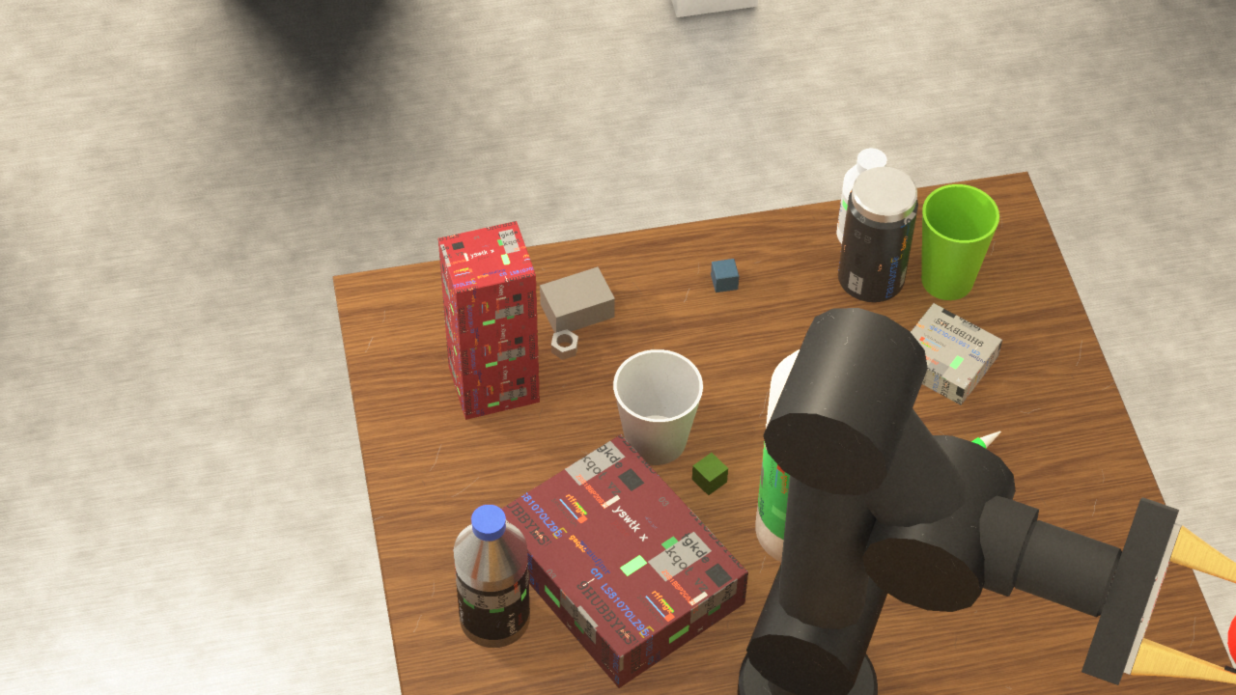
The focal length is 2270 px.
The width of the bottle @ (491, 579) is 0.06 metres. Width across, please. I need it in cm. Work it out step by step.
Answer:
Real size ≈ 6.0 cm (given)
No estimate is needed, so the answer is 6.0 cm.
